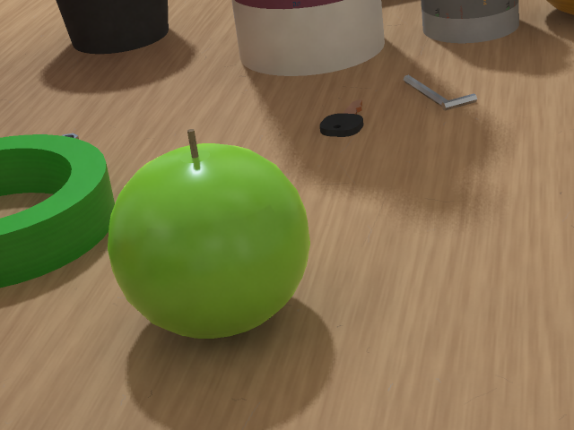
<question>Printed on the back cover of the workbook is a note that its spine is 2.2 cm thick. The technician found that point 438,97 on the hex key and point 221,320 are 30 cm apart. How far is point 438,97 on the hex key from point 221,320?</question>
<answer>The stated value is 30 cm.</answer>
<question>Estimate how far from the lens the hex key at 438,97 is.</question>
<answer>Depth: 73.9 cm.</answer>
